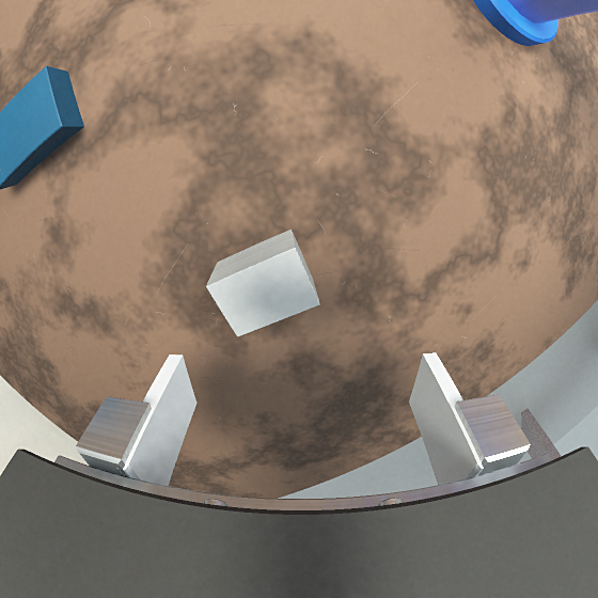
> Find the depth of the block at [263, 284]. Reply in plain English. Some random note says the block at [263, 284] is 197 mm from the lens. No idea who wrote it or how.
Estimated at 160 mm.
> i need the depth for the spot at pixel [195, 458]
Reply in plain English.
Close to 304 mm.
